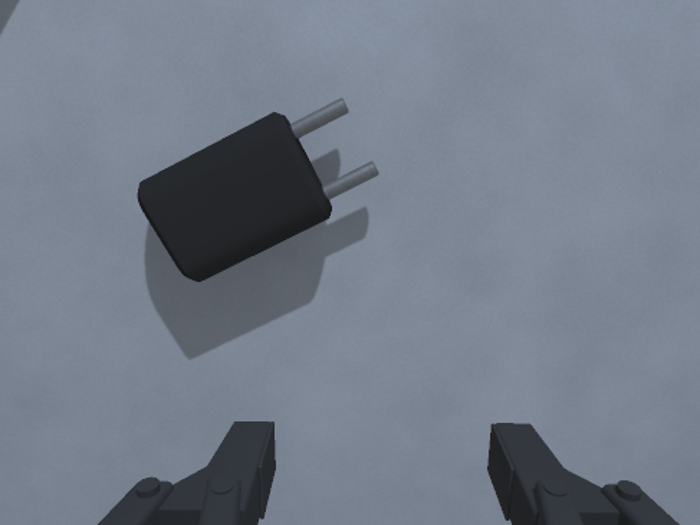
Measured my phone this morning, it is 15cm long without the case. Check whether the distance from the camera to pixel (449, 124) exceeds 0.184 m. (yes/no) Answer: No
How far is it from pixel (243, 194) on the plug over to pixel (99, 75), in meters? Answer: 0.055
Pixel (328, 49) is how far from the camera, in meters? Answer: 0.147
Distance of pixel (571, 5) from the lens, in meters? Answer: 0.144
